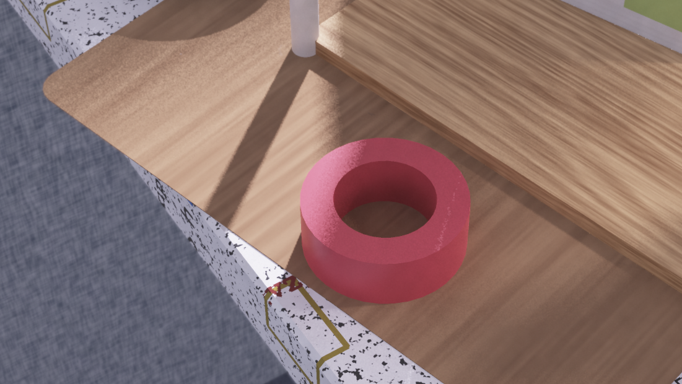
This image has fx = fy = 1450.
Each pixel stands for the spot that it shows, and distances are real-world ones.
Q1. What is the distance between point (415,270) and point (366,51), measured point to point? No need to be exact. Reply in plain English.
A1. 11 centimeters or so.

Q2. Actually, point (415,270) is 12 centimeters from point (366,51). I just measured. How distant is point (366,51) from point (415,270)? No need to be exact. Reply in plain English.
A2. You said it's 12 centimeters.

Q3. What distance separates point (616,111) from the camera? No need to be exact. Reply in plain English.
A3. It's 55 centimeters away.

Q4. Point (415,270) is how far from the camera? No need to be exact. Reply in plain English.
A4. That's 49 centimeters.

